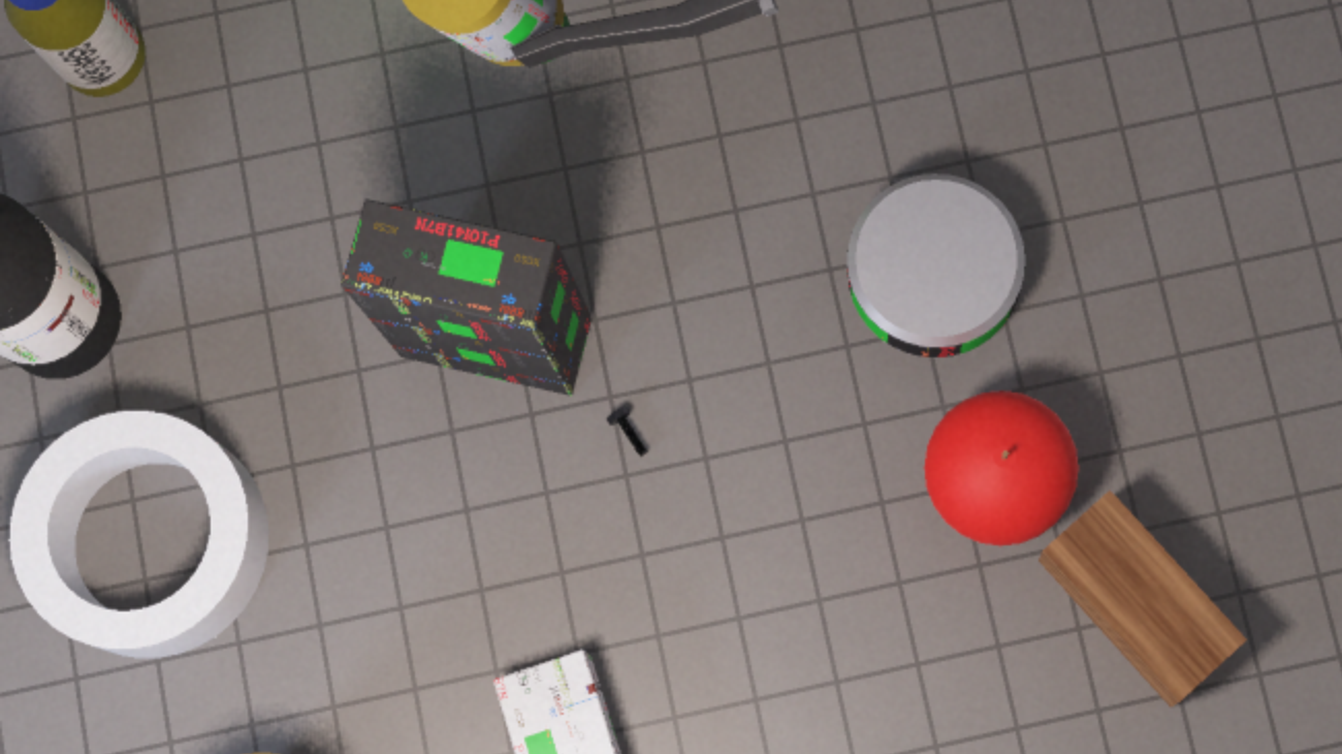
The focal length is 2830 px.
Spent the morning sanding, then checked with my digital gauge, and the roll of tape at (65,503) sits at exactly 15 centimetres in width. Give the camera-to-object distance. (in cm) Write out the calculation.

Actual size = 15.0 cm, as given
Opposite edges: (25, 478), (252, 592)
Apparent size = sqrt((252 - 25)**2 + (592 - 478)**2) = 254 px
Depth = focal length * actual size / apparent size = 2830 * 15.0 / 254 = 167.1 cm
